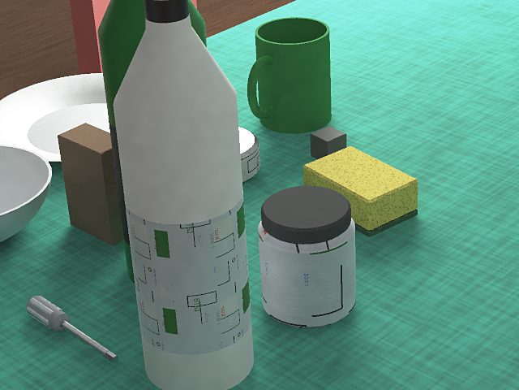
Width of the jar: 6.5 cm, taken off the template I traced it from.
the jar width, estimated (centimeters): 6.5
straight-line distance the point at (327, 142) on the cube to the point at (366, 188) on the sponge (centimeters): 10.9
